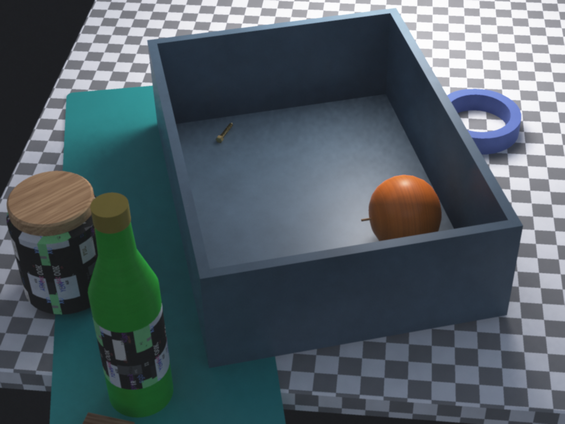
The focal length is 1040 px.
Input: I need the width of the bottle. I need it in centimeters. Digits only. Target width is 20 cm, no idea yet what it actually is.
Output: 5.9
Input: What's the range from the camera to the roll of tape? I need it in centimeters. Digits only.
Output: 128.4
